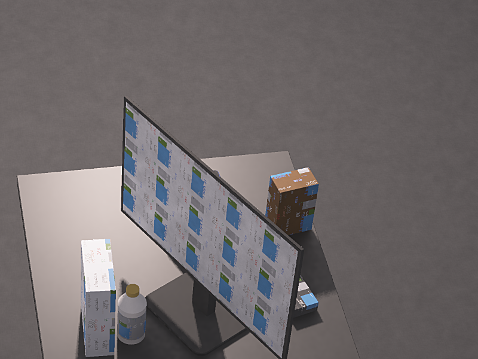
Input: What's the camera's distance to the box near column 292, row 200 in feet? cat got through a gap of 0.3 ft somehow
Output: 11.3 ft
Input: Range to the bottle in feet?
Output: 10.4 ft
